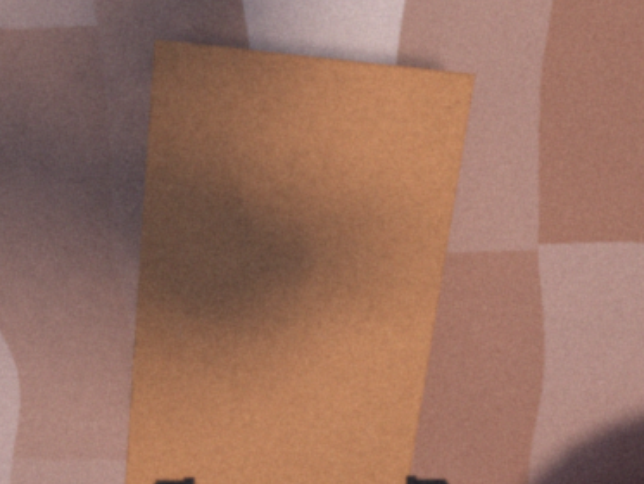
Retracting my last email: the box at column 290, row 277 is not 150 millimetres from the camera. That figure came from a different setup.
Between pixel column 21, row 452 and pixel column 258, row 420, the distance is 107 millimetres.
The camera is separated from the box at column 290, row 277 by 190 millimetres.
